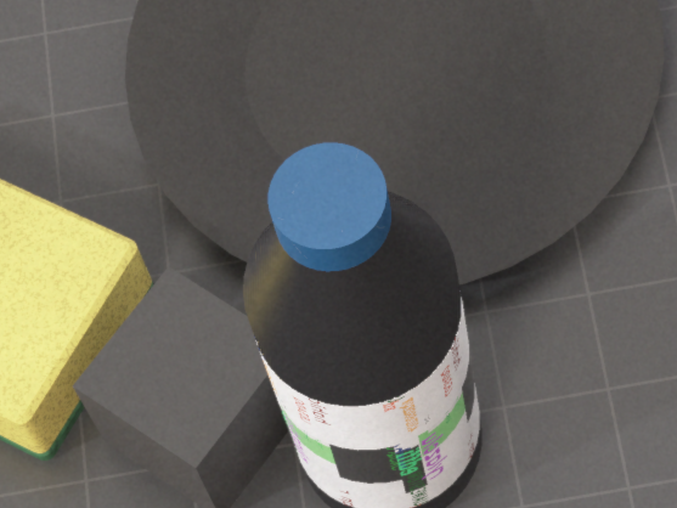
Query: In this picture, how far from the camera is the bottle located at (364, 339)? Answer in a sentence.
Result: Relative to the camera, the bottle located at (364, 339) sits at a depth of 0.591 metres.
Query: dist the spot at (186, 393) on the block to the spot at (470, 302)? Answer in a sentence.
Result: The Euclidean distance from the spot at (186, 393) on the block to the spot at (470, 302) measures 0.108 metres.
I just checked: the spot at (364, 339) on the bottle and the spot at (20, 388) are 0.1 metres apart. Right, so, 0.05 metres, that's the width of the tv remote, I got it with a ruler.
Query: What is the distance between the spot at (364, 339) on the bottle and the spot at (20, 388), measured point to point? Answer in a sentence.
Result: The segment joining the spot at (364, 339) on the bottle and the spot at (20, 388) has a length of 0.1 metres.
